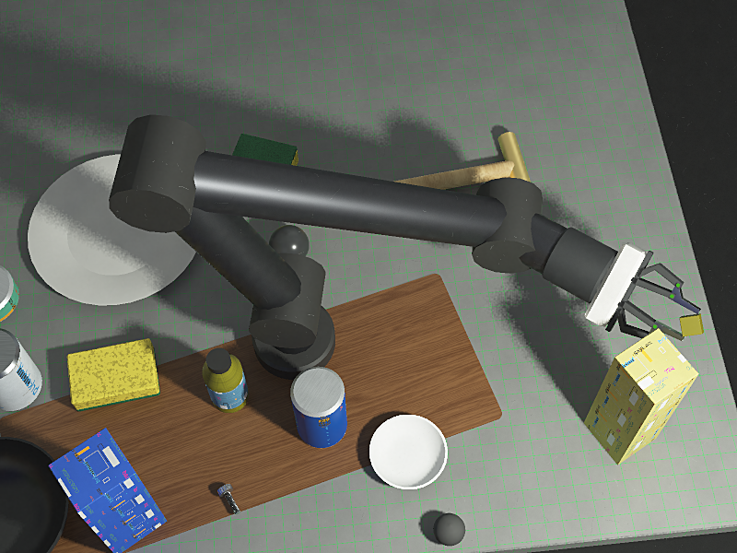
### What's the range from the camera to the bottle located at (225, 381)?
135.7 cm.

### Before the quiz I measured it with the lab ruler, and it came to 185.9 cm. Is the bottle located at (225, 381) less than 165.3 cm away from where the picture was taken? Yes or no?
No.

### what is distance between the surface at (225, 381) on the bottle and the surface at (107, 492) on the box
31 cm.

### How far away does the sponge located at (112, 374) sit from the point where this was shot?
196.1 cm.

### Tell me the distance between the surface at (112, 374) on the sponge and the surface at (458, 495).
65.4 cm.

